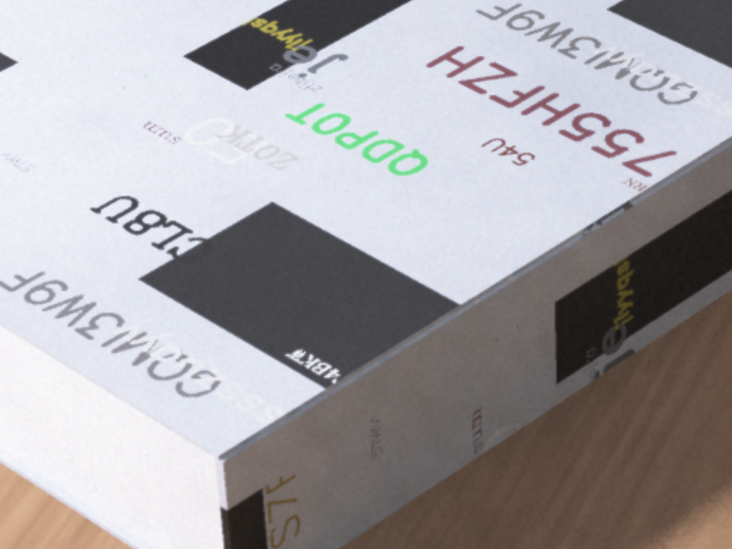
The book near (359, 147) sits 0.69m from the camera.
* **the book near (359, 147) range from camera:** 0.69m
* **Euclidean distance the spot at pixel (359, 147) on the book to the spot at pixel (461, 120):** 0.02m
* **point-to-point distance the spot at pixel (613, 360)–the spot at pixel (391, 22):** 0.09m
